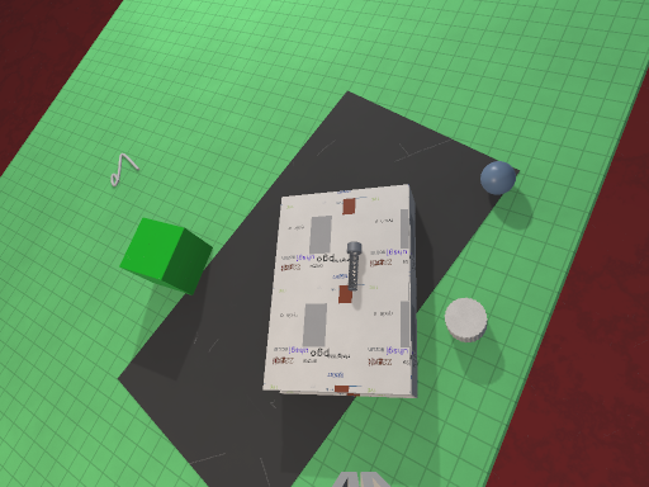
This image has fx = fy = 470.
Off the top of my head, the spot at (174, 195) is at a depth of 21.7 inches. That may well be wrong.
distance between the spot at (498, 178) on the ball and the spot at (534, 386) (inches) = 37.5
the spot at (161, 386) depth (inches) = 17.9
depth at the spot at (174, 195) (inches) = 21.2
